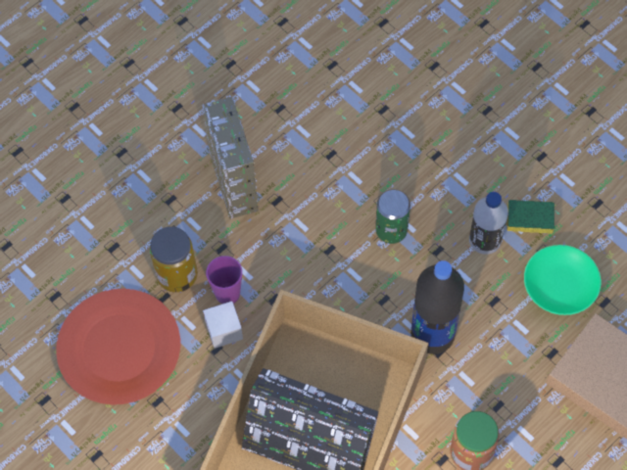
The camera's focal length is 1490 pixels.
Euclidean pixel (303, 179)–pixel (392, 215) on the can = 0.9 feet.
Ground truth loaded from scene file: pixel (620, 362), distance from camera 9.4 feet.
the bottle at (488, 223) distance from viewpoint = 9.5 feet.
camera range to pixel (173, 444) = 9.4 feet.
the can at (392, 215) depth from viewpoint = 9.6 feet.
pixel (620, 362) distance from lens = 9.4 feet.
